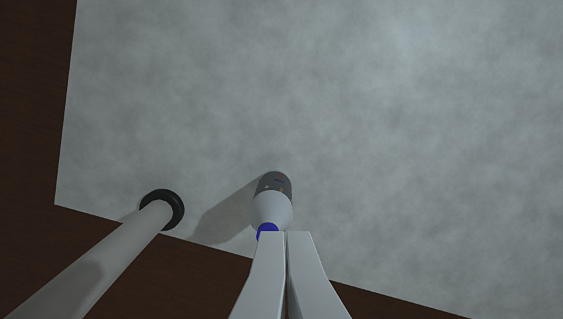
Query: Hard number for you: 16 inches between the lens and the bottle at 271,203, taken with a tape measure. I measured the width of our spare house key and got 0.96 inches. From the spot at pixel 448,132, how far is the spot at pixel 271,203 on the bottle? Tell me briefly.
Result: I get 15.5 inches.
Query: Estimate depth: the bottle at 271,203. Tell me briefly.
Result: It's 16 inches away.
